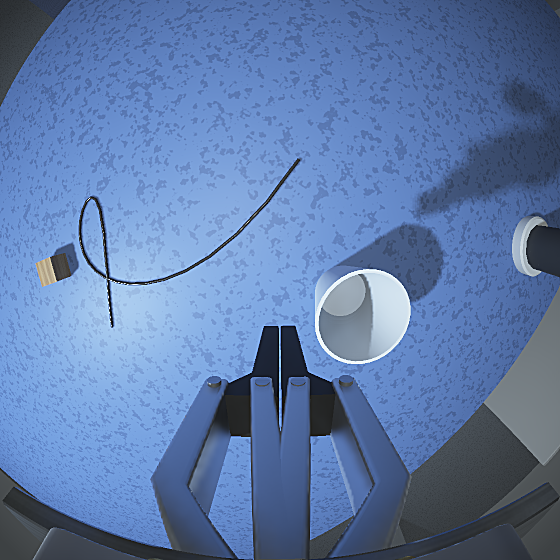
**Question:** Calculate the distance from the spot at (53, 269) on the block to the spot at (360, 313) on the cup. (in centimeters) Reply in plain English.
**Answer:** About 36.9 cm apart.

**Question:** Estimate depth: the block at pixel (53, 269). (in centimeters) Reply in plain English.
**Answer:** Somewhere near 25.8 cm.

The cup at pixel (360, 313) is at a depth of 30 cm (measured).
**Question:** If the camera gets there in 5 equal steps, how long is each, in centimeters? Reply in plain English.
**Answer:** It works out to 6 cm.

